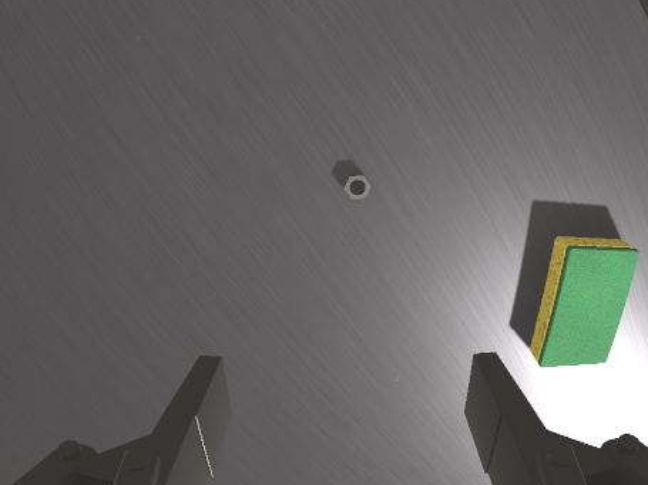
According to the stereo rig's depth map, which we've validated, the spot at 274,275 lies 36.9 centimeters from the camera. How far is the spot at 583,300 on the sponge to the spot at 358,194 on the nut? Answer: 21.4 centimeters
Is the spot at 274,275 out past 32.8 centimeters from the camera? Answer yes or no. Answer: Yes
